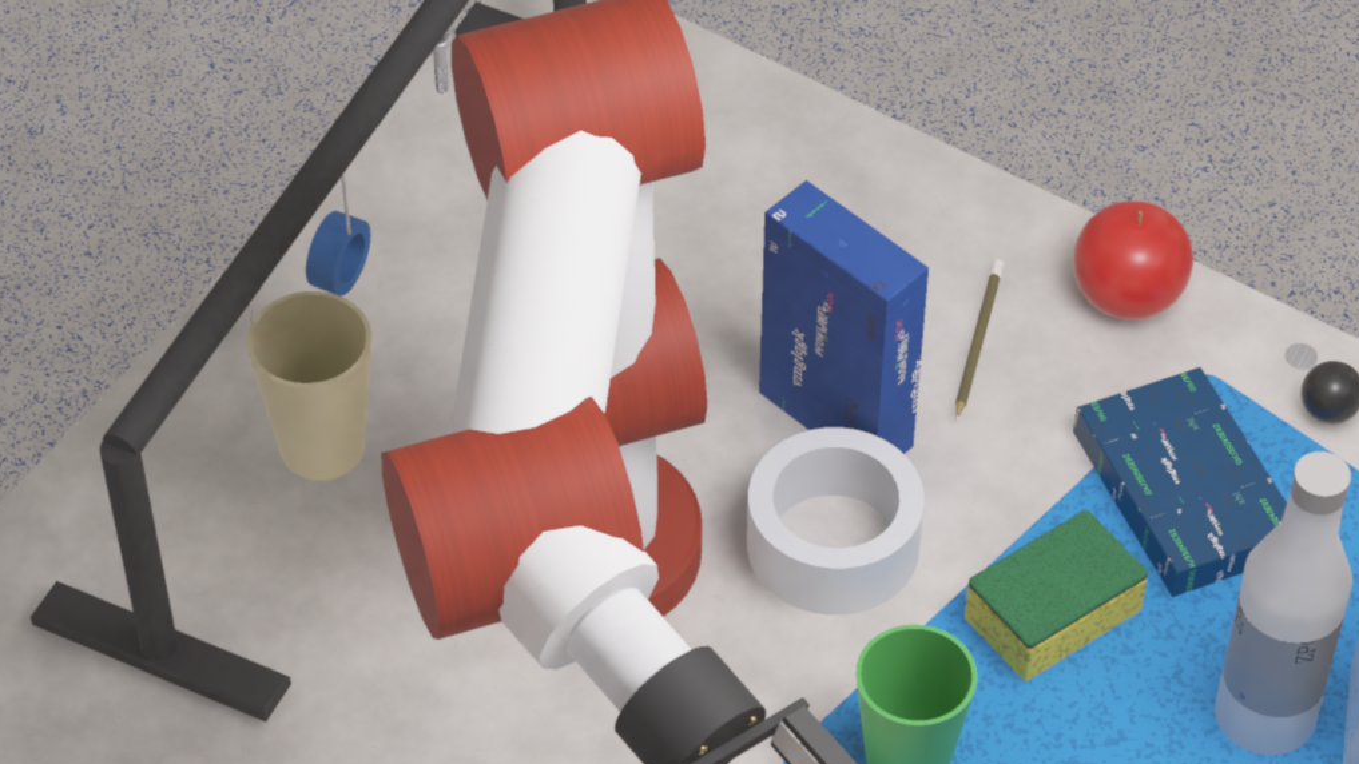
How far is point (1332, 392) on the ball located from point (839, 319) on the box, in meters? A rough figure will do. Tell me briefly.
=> 0.3 metres
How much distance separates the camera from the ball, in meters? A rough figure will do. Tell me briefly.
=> I'd estimate 2.2 metres.
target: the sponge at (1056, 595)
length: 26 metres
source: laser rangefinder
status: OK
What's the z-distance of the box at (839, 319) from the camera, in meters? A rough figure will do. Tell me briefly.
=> 2.2 metres from the camera.
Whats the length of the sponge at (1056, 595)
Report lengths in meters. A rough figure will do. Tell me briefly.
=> I think there's been a mix-up: it looks like 0.1 metres, not 26 metres.
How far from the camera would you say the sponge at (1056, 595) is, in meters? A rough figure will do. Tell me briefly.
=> Somewhere near 2.1 metres.
